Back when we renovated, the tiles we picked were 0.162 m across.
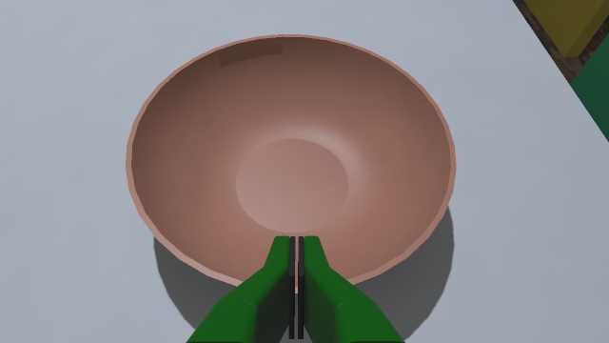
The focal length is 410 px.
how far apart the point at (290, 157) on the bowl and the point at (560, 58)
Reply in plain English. Around 1.921 m.
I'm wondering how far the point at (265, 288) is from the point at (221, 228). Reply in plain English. About 0.158 m apart.
